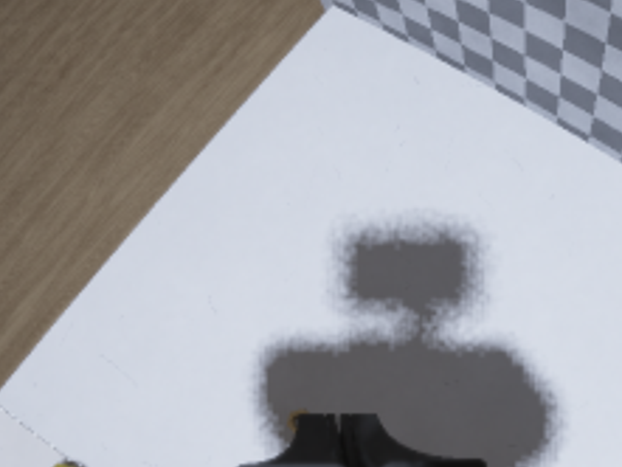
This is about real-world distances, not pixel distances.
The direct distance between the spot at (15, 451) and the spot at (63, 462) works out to 4 cm.
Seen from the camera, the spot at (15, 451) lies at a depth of 39 cm.
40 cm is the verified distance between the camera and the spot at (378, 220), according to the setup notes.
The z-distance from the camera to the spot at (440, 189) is 40 cm.
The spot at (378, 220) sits 40 cm from the camera.
